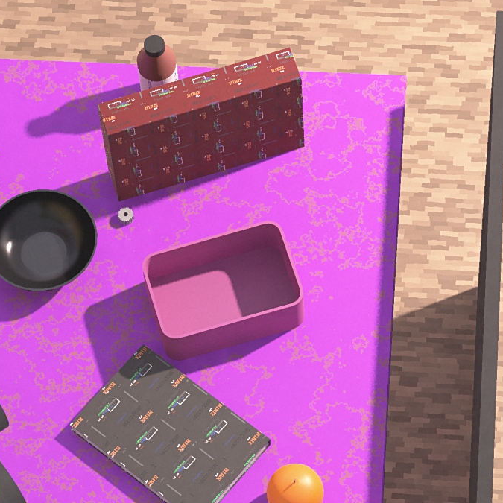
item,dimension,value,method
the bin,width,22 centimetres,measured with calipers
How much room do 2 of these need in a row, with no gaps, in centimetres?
44 centimetres

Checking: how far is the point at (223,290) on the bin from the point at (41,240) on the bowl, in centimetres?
~28 centimetres

